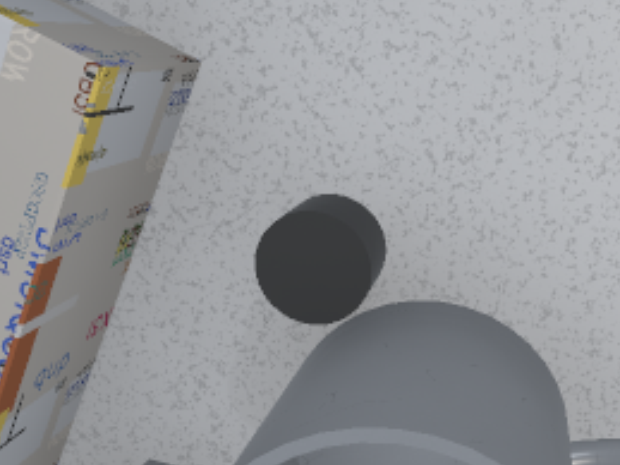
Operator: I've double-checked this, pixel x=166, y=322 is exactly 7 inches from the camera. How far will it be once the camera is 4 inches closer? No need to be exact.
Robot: It works out to 3 inches.
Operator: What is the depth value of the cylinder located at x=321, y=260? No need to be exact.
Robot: 6 inches from the camera.
